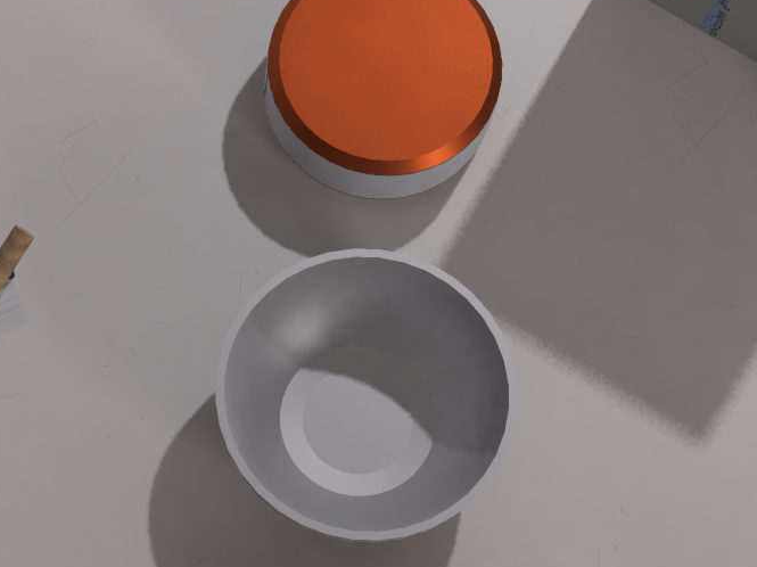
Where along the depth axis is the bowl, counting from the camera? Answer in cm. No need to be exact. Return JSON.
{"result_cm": 103}
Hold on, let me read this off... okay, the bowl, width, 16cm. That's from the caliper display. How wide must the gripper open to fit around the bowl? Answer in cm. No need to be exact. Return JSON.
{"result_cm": 16}
